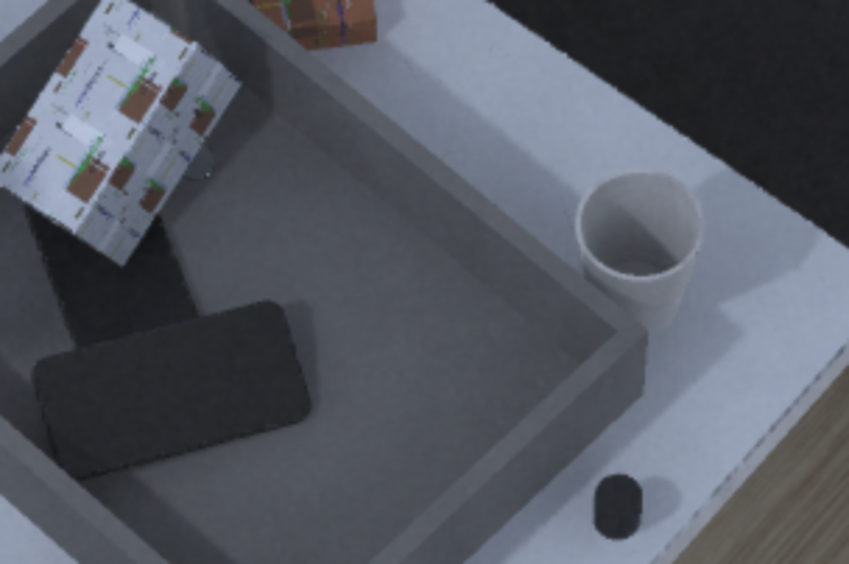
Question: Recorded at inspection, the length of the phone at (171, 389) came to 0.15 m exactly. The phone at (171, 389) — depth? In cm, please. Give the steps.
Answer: Actual size = 15.0 cm (given)
Opposite edges: (46, 423), (297, 356)
Apparent size = √((297 - 46)² + (423 - 356)²) = 260 px
Focal length ≈ 4840 px
Depth = focal length × actual size / apparent size = 4840 × 15.0 / 260 = 279.2 cm
